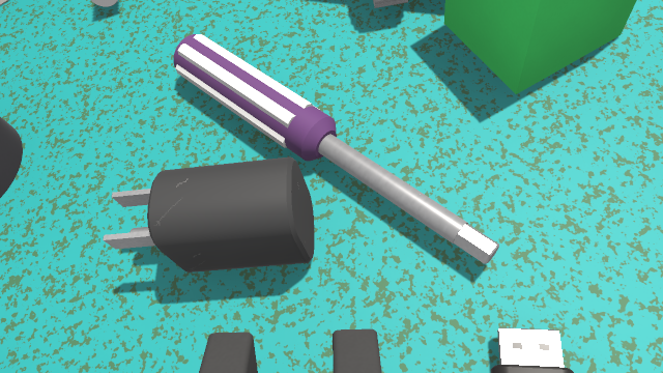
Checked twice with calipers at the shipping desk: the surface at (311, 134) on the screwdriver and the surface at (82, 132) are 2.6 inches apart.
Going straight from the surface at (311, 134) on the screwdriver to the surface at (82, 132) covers 2.6 inches.
